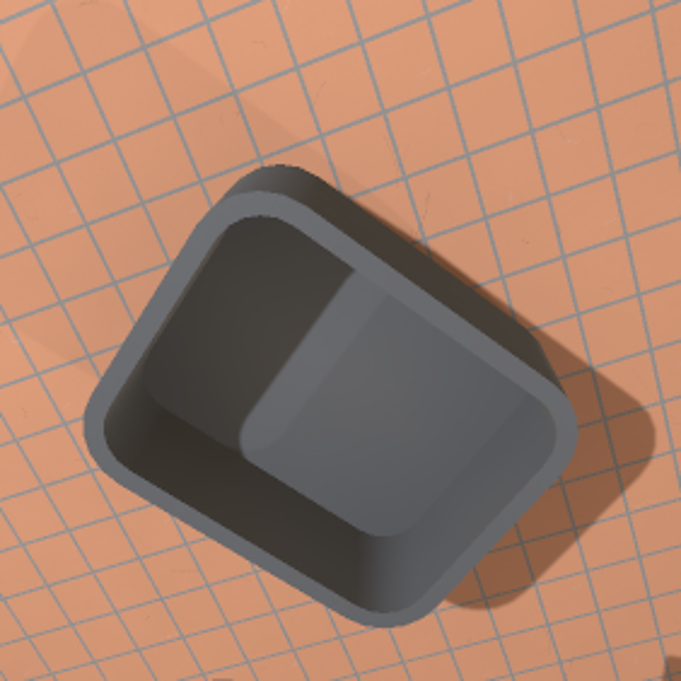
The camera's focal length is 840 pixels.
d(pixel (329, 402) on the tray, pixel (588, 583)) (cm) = 10.7
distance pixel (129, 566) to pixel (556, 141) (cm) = 18.6
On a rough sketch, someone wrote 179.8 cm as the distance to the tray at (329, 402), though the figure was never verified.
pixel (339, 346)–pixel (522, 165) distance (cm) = 7
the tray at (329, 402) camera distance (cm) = 24.8
